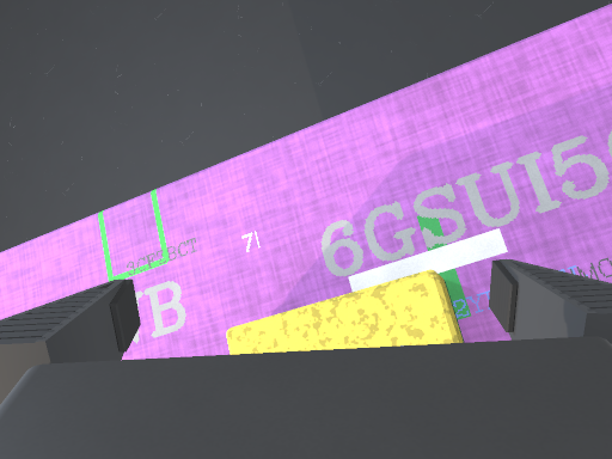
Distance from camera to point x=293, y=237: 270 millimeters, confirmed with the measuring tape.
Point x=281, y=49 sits 988 millimeters from the camera.
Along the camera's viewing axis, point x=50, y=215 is 1097 millimeters out.
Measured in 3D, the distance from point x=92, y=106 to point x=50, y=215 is 235 millimeters.
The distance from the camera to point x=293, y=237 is 270 millimeters.
